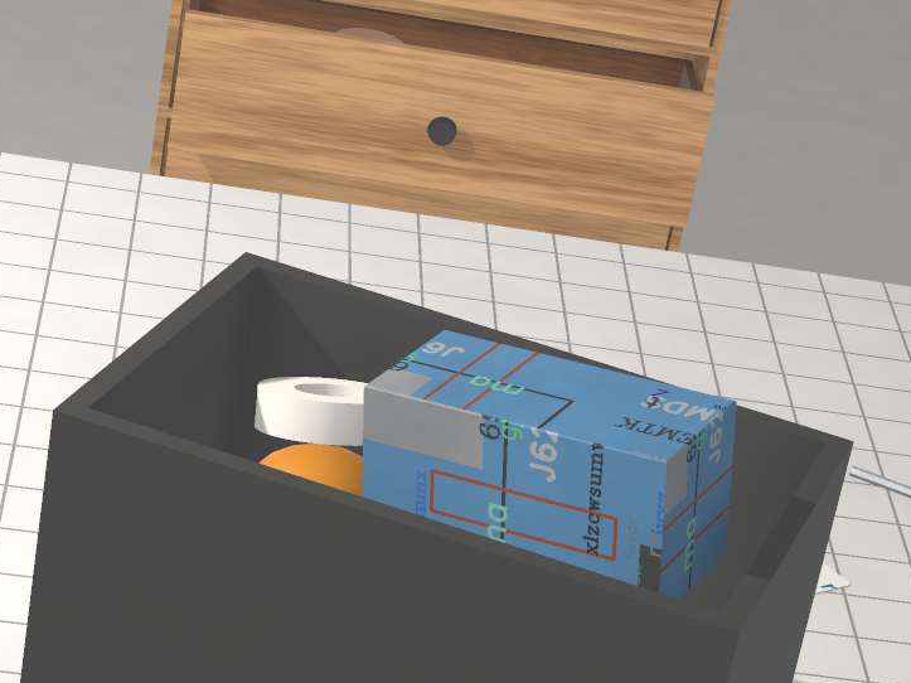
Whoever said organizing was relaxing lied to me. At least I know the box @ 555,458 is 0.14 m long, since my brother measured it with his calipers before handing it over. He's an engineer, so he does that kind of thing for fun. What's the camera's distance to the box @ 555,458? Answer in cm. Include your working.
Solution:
Physical size ≈ 14.0 cm (your figure)
Edges: (363, 416), (728, 505)
Size in pixels = √((728 − 363)² + (505 − 416)²) = 376 px
Focal length ≈ 3110 px
Distance = focal length × physical size ÷ size in pixels = 3110 × 14.0 ÷ 376 = 115.8 cm
